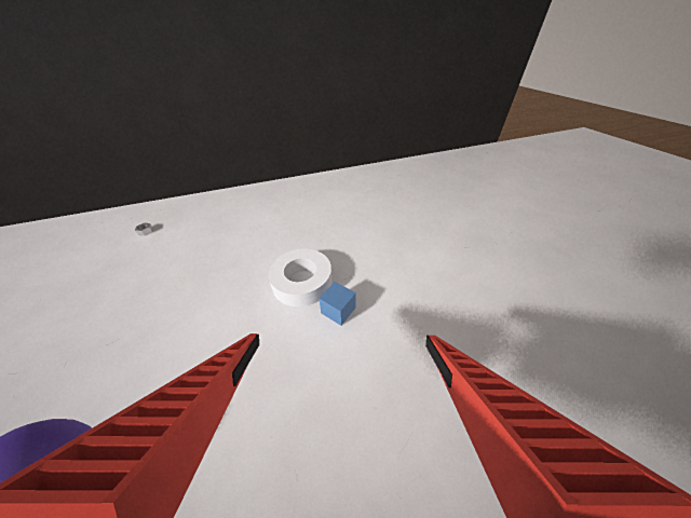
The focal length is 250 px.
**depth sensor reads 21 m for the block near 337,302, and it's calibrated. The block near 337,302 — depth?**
That 21 m doesn't fit this picture. I'd estimate 21.4 cm.

